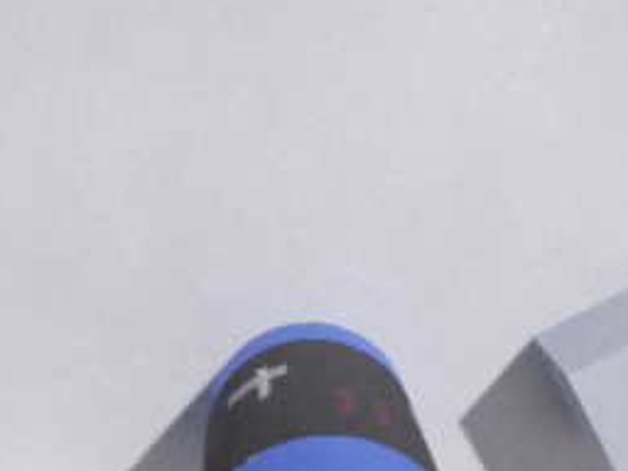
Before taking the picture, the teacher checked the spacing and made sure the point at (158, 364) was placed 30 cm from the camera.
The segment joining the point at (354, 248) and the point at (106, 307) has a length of 6.7 cm.
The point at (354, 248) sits 29.7 cm from the camera.
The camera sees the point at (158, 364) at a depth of 30 cm.
